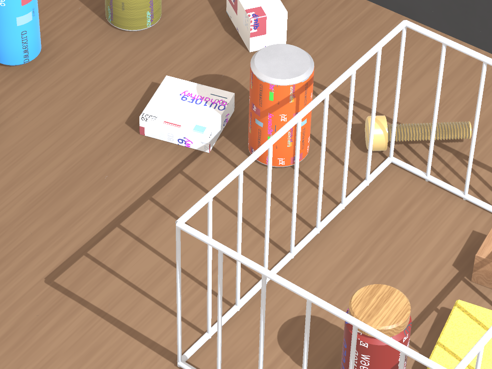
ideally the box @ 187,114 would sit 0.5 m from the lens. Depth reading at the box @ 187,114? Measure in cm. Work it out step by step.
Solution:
True size ≈ 8.7 cm
Edges: (148, 103), (226, 124)
Size in pixels = √((226 - 148)² + (124 - 103)²) = 81 px
Focal length ≈ 1690 px
Distance = focal length · true size / size in pixels = 1690 · 8.7 / 81 = 181.5 cm
